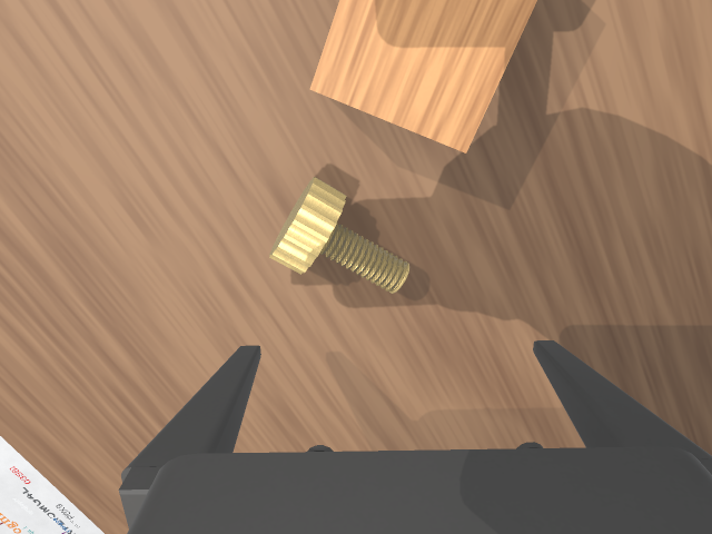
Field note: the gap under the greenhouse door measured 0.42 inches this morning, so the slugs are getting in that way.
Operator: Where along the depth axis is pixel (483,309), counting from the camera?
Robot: Somewhere near 7.1 inches.
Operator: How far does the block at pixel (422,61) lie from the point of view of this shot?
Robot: Close to 4.2 inches.
